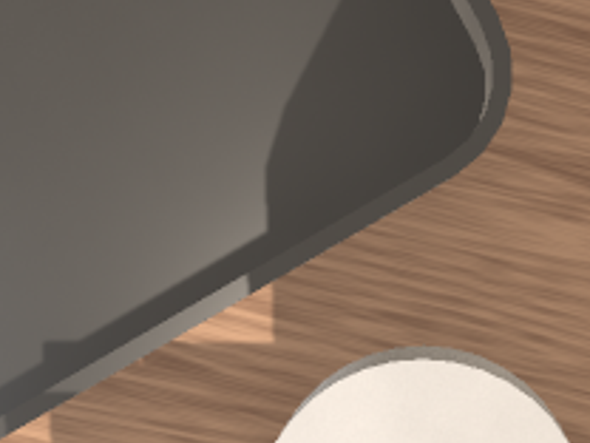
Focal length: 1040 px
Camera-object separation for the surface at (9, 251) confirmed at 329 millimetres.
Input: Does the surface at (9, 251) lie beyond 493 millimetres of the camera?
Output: no
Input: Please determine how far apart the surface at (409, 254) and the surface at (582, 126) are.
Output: 65 millimetres
